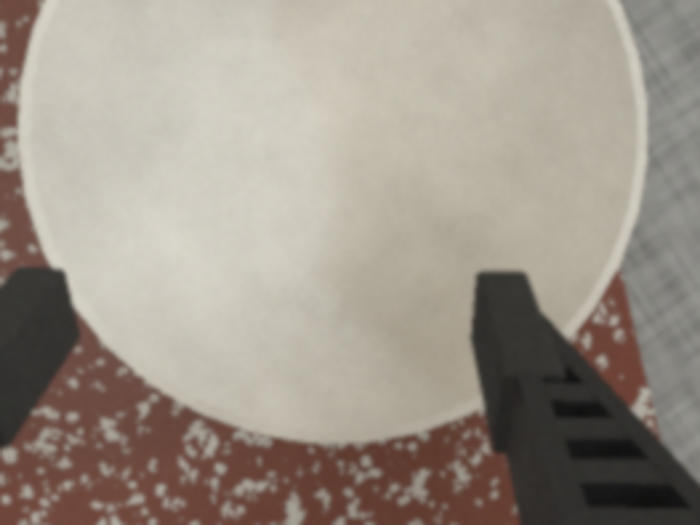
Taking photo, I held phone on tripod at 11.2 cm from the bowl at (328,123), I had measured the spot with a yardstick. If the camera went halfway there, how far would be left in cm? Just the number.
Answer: 5.6
